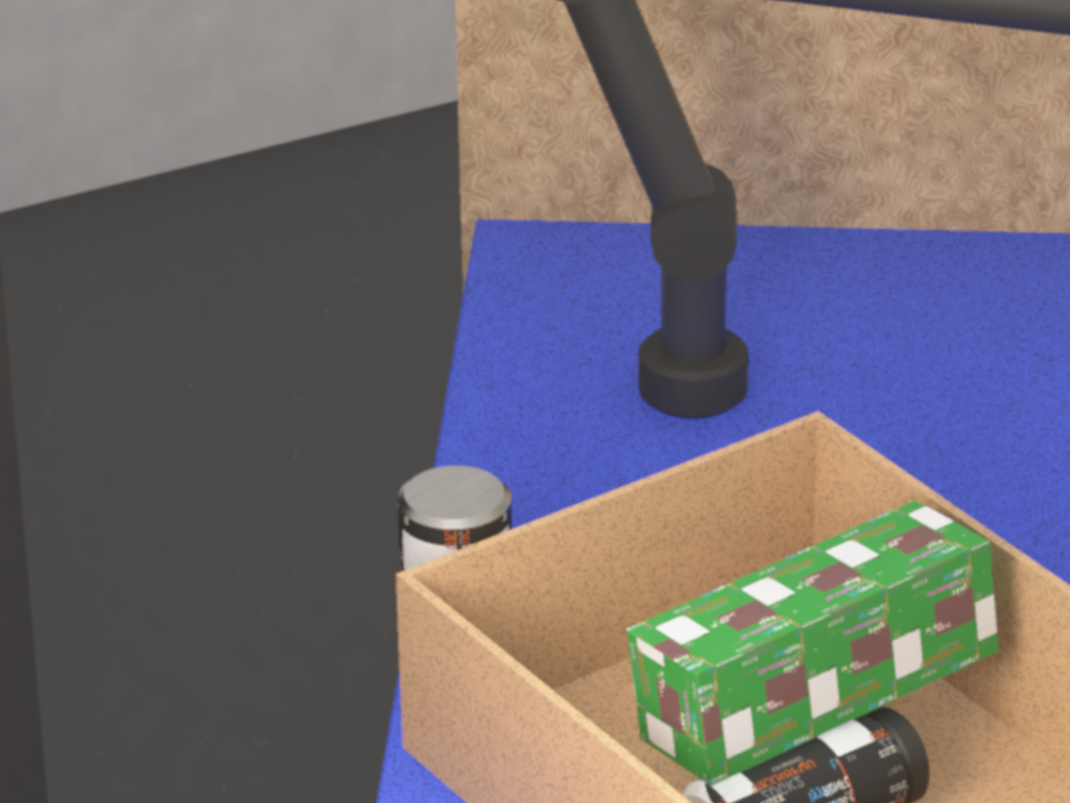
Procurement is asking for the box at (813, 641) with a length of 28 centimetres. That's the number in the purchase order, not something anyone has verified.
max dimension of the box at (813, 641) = 22 centimetres
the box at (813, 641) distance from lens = 258 centimetres
